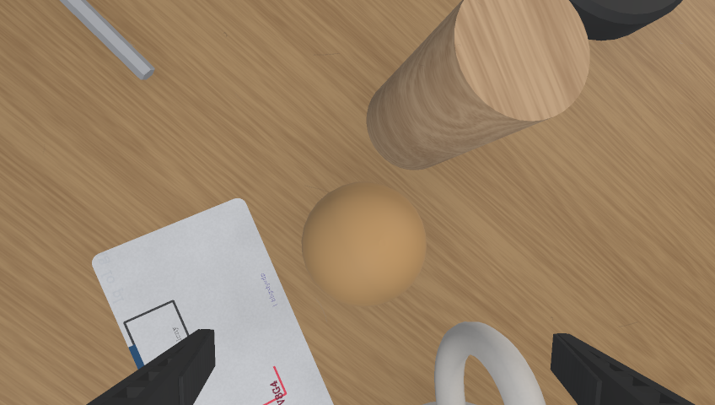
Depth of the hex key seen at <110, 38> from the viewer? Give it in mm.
169 mm
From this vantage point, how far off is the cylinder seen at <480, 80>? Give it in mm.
120 mm
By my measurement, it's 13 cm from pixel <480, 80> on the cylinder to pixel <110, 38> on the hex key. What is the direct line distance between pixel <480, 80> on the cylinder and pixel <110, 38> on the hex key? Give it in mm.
130 mm
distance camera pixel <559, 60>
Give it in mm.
130 mm
